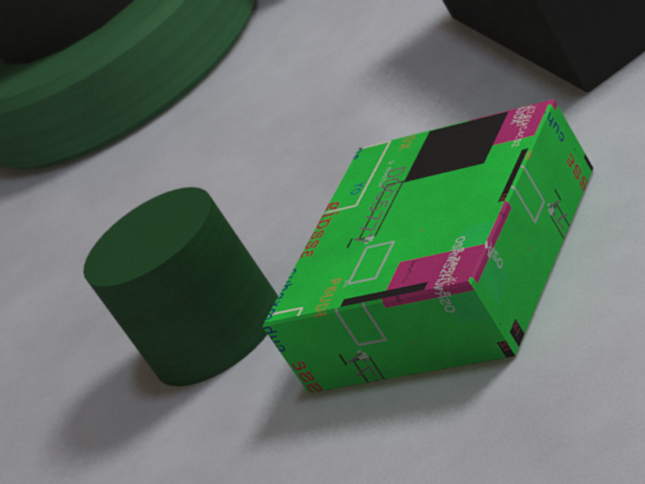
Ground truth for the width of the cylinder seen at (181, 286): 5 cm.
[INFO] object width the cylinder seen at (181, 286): 5 cm
